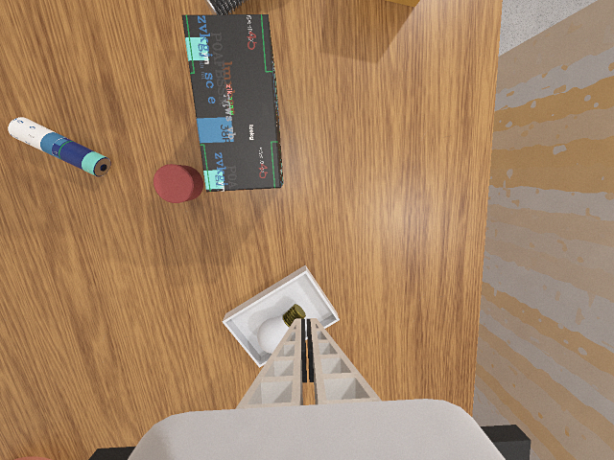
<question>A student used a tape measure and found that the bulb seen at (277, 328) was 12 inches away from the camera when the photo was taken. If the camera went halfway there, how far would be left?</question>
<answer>6 inches</answer>
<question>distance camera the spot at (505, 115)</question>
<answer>27.7 inches</answer>
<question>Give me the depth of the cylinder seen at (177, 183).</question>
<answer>10.3 inches</answer>
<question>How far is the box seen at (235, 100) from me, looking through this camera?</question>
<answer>6.9 inches</answer>
